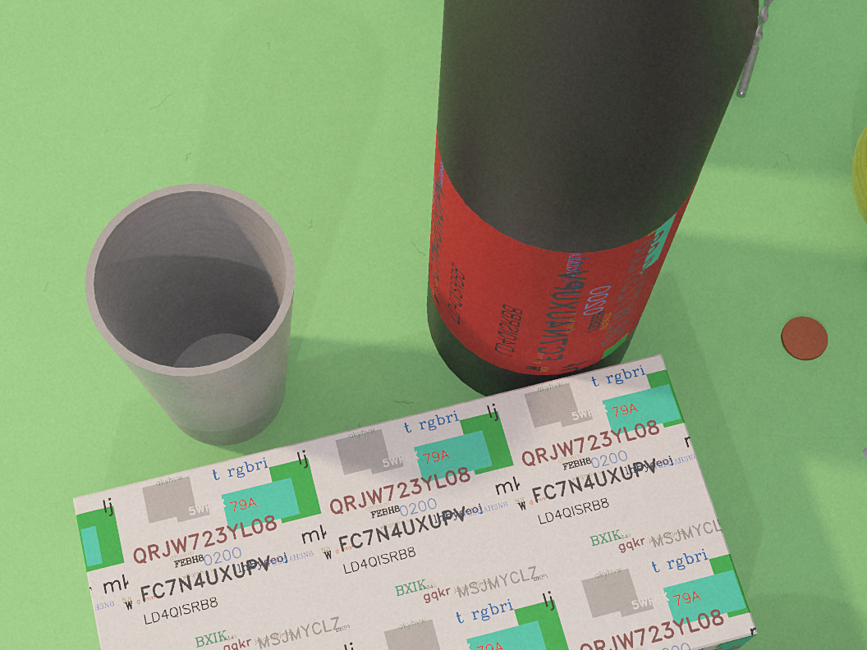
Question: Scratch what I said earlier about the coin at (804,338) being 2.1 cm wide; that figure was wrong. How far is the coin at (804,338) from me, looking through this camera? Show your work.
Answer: Actual span ≈ 2.0 cm
Edge pixels: (781, 338), (828, 338)
Apparent span = 828 - 781 = 47 px
Focal length ≈ 1510 px
Distance = focal length · actual span / apparent span = 1510 · 2.0 / 47 = 64.3 cm
